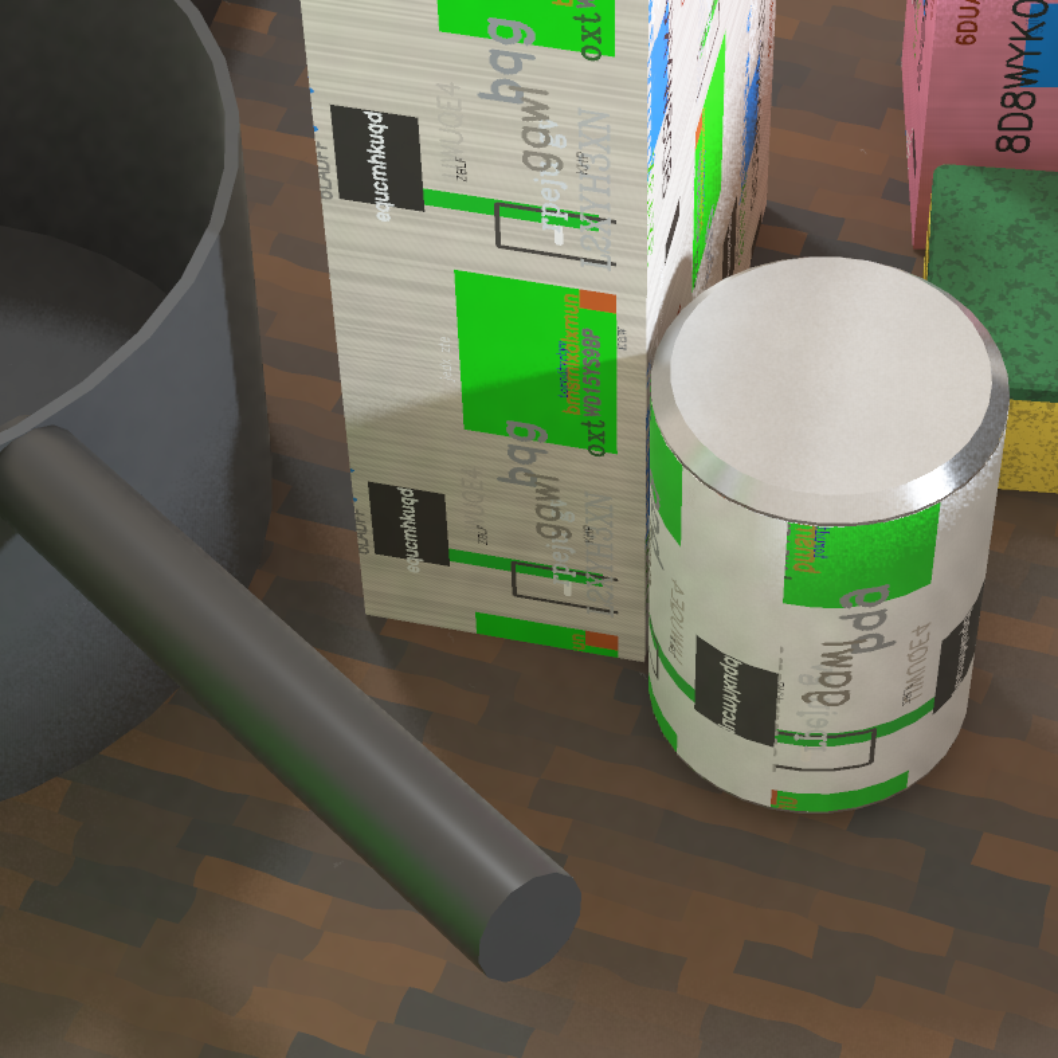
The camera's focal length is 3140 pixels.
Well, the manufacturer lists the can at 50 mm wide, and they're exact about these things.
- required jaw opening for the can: 50 mm
